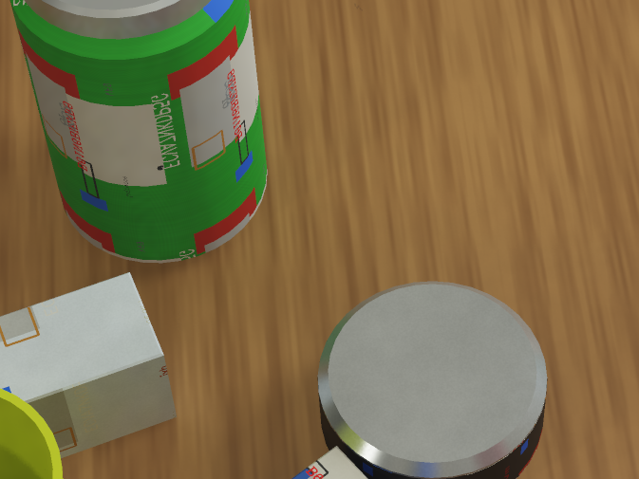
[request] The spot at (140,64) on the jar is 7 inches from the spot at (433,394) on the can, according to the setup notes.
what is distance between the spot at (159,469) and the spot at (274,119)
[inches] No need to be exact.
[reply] 8
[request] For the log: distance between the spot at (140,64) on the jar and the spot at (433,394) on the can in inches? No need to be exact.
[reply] 7
